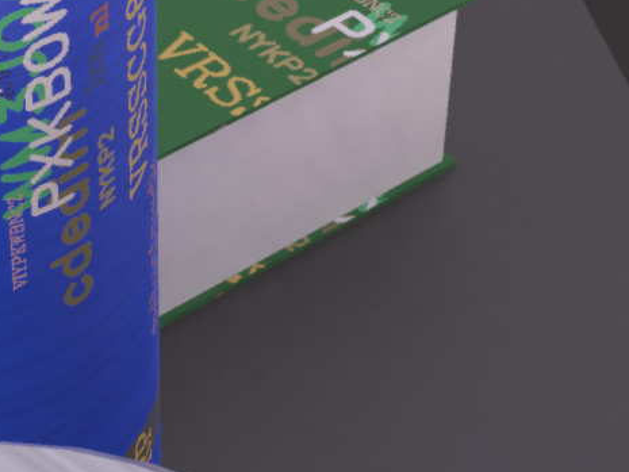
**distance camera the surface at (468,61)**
~40.8 cm

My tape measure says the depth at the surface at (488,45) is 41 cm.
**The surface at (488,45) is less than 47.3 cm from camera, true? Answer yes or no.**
Yes

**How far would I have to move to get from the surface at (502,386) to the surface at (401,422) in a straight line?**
~1.8 cm

